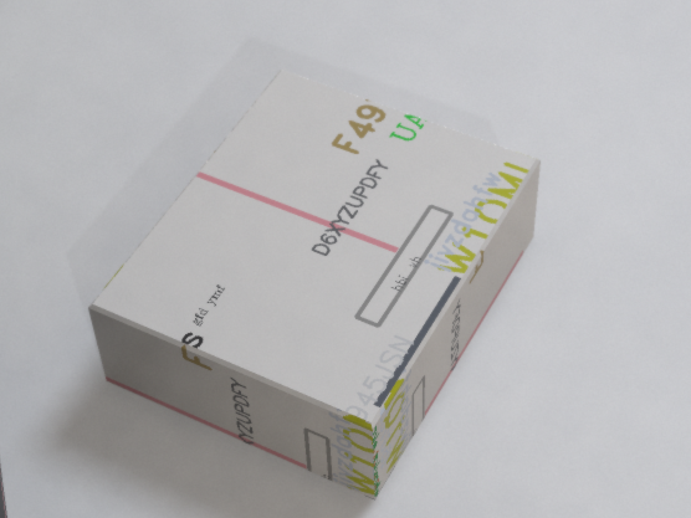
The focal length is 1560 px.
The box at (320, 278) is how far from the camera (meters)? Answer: 0.333 m.
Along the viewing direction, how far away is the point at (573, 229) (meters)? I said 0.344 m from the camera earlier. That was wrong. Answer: 0.377 m.
